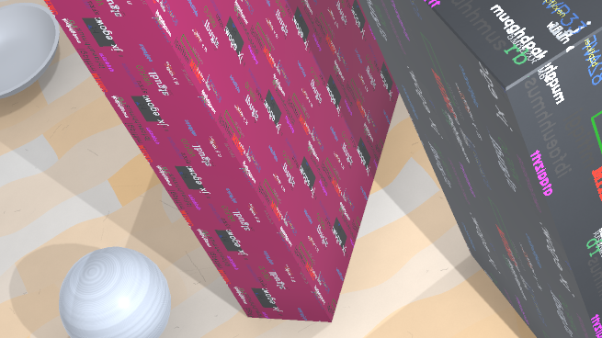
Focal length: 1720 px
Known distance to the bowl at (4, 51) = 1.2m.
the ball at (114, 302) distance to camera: 0.95m.
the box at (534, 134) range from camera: 0.65m.
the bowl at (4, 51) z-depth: 1.2m.
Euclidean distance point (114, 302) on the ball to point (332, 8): 0.2m.
